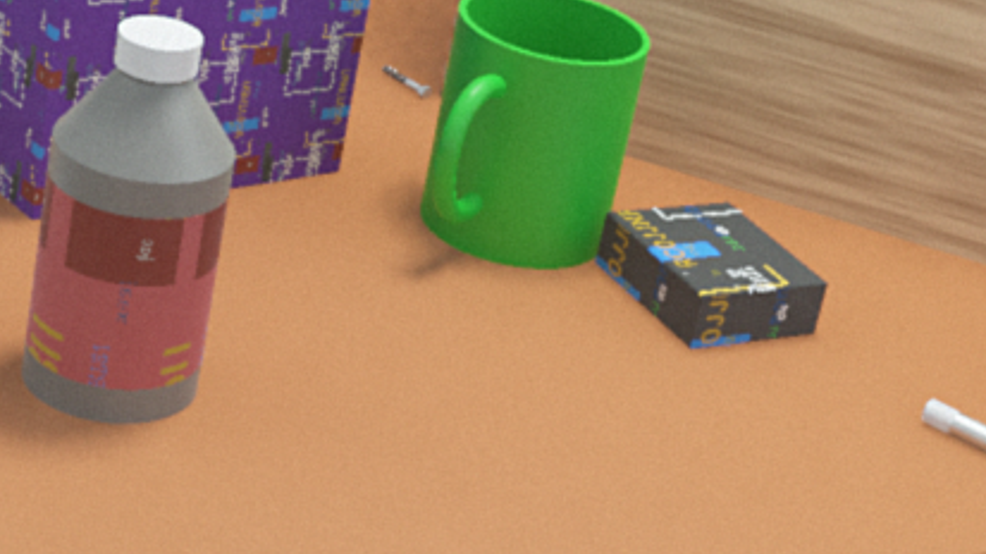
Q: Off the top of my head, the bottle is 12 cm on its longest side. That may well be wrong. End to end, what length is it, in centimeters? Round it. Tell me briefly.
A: The span of the bottle along its longest direction is 15 cm.
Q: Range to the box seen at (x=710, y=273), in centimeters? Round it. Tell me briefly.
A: The box seen at (x=710, y=273) has a depth from the camera of 118 cm.
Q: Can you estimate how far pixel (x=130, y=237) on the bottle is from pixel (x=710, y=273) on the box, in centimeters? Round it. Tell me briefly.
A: From pixel (x=710, y=273) on the box to pixel (x=130, y=237) on the bottle it is 29 cm.
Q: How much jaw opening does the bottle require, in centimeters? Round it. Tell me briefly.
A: The width across the bottle works out to 6 cm.
